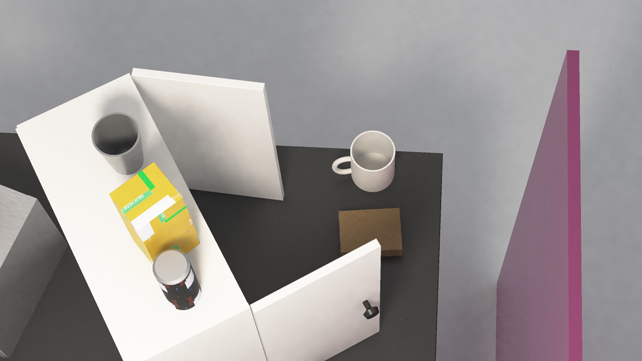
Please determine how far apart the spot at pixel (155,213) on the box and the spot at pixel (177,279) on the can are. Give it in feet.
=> 0.3ft
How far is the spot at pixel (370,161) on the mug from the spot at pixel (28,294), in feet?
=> 2.3ft
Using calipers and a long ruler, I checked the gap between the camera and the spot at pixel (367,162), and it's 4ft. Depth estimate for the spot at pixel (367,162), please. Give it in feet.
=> 4ft
